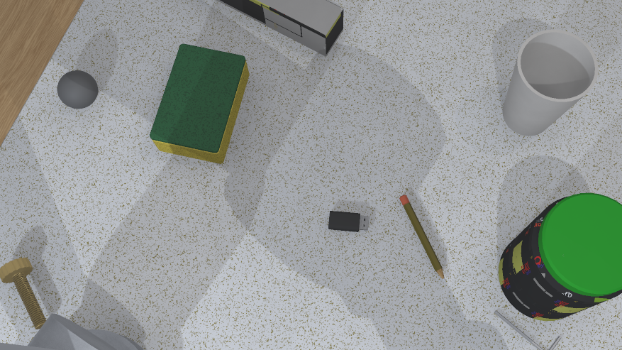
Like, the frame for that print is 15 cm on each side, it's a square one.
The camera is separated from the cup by 71.3 cm.
